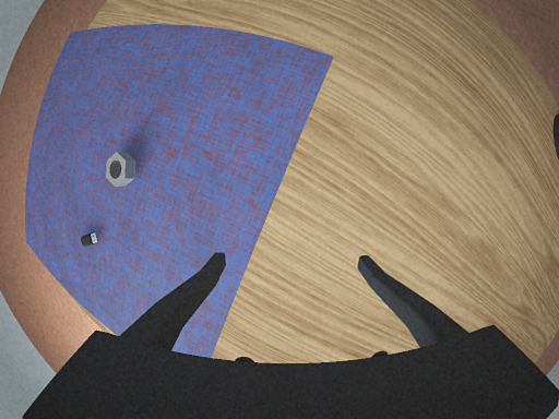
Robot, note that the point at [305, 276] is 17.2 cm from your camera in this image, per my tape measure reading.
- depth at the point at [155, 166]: 17.4 cm
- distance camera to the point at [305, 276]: 17.2 cm
